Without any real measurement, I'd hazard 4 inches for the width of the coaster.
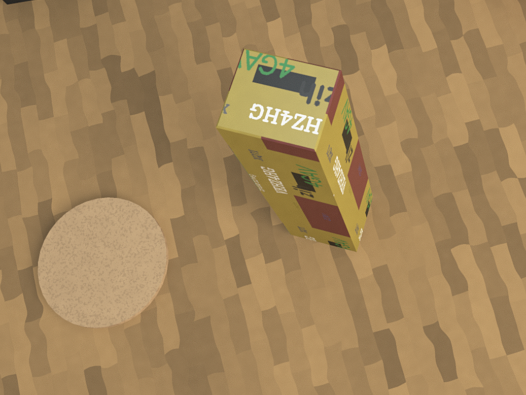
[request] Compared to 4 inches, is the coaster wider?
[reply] no
